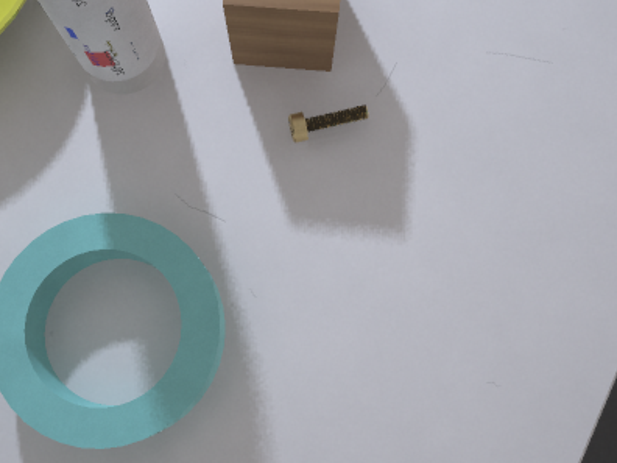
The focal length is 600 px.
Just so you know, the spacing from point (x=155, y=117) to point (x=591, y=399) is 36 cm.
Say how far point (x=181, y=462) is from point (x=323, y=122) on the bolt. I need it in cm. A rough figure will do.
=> about 25 cm
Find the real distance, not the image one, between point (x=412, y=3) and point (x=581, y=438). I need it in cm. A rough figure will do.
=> about 33 cm
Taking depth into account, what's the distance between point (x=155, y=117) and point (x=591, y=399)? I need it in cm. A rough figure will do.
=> 36 cm
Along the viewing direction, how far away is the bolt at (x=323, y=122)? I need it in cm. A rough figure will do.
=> about 43 cm
